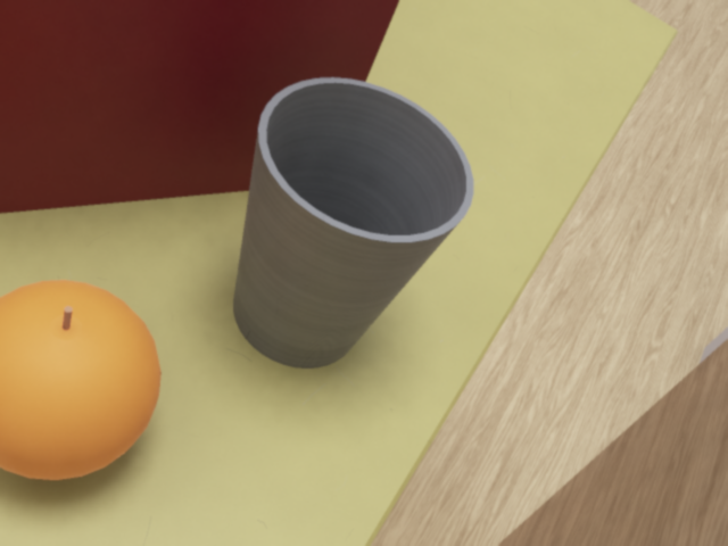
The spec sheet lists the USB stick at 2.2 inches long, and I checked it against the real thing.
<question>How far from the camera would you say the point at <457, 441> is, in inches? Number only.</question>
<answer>52.3</answer>
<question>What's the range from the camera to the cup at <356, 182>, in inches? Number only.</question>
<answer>15.2</answer>
